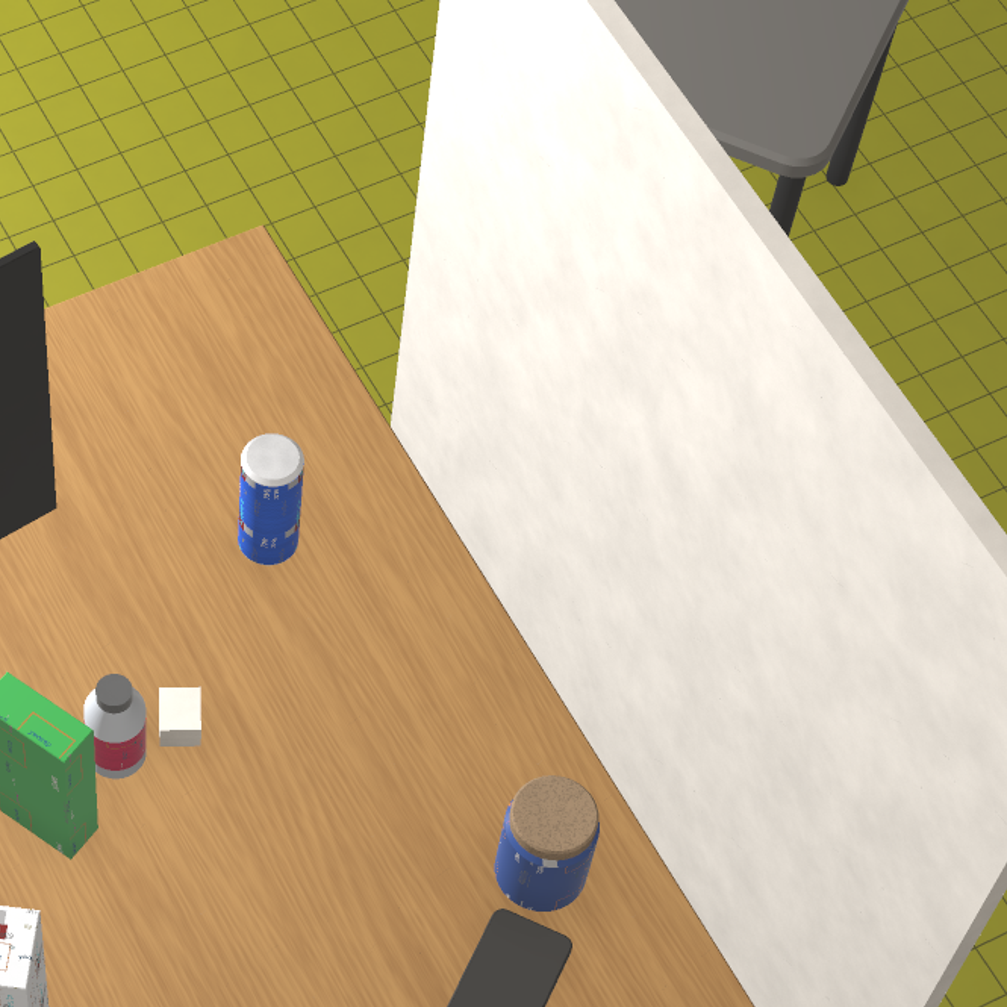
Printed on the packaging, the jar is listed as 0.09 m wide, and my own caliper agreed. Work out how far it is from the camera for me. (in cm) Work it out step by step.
Actual span = 9.0 cm (from the question)
Edge pixels: (501, 833), (593, 853)
Span in the image = √((593 - 501)² + (853 - 833)²) = 94 px
Focal length ≈ 2910 px
Distance = focal length × actual span / span in the image = 2910 × 9.0 / 94 = 278.6 cm
